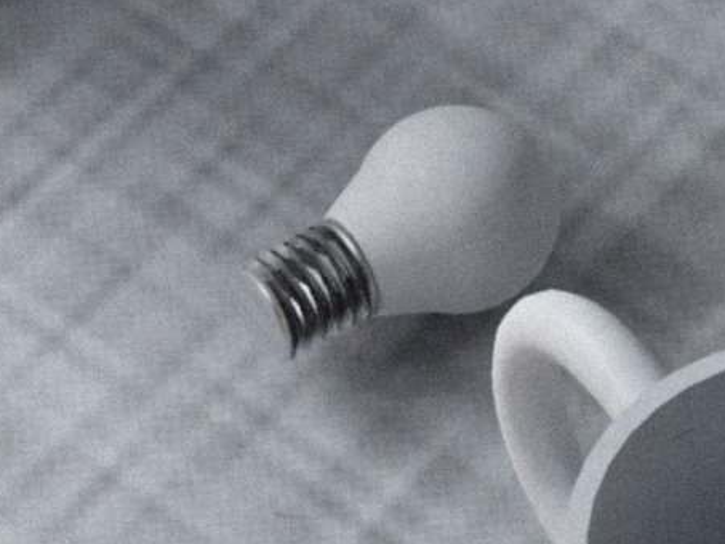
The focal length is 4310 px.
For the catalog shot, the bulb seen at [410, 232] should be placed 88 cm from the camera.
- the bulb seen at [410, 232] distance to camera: 65 cm
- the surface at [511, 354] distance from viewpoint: 61 cm
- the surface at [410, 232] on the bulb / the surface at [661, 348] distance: 5 cm
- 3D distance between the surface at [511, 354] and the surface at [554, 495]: 3 cm
